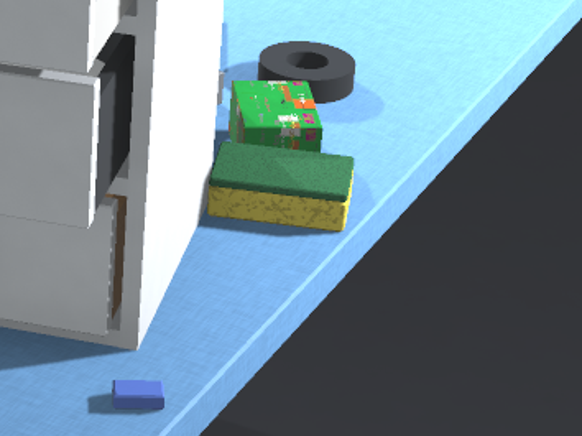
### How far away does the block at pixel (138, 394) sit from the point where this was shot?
1.27 m.

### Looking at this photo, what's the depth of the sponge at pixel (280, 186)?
1.47 m.

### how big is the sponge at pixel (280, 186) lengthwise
About 0.09 m, I think.

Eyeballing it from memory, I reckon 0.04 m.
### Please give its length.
Around 0.09 m long.

